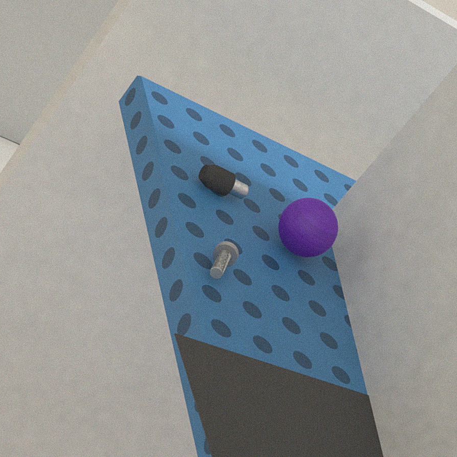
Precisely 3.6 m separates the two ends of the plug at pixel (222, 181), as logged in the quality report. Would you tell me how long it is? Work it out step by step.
3.6 m can't be right, so I'll go by the picture.
Depth: about 86.8 cm
Edges: (200, 170), (246, 193)
Size in pixels = sqrt((246 - 200)^2 + (193 - 170)^2) = 51 px
Focal length: about 1310 px
True size = depth * size in pixels / focal length = 86.8 * 51 / 1310 = 3.4 cm
